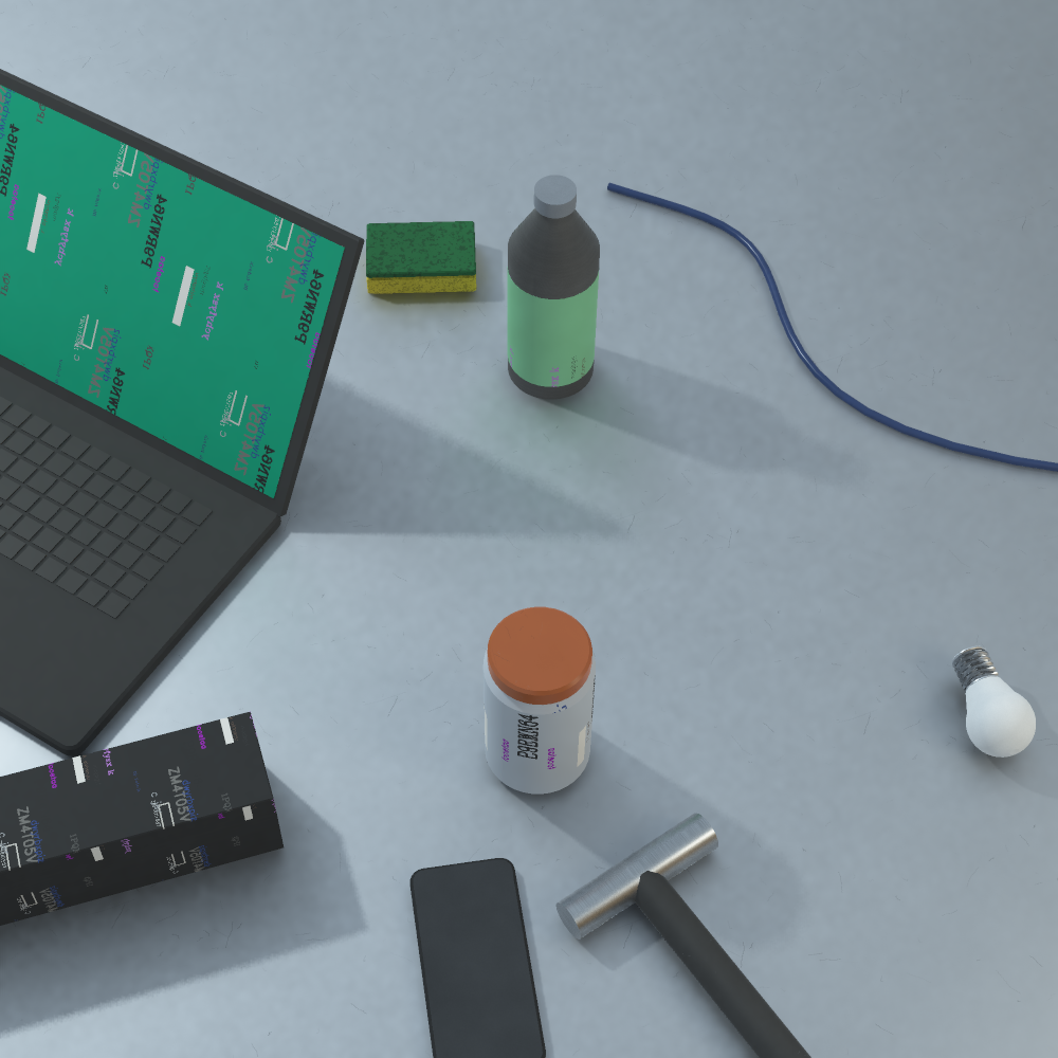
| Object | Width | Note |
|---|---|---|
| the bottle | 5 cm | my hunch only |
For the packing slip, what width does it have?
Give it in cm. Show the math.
Distance from the camera ≈ 139.1 cm
Opposite edges: (508, 287), (597, 287)
Size in pixels = 597 - 508 = 89 px
Focal length ≈ 1910 px
Physical size = distance from the camera · size in pixels / focal length = 139.1 · 89 / 1910 = 6.5 cm
